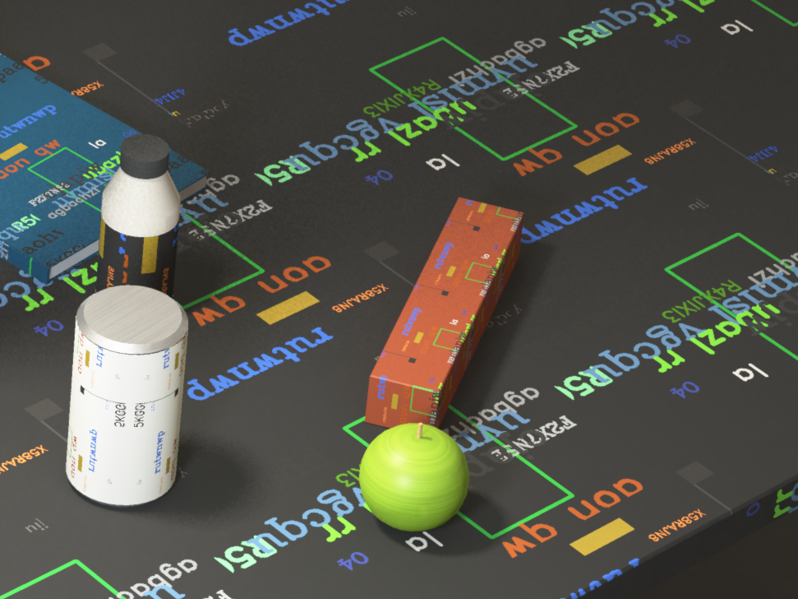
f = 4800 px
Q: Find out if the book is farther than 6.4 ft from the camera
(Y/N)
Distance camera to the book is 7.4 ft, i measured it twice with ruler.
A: Y.
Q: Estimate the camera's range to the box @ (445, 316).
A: 7.1 ft.
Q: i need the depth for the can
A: Depth: 6.7 ft.
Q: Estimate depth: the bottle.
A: It's 7 ft away.
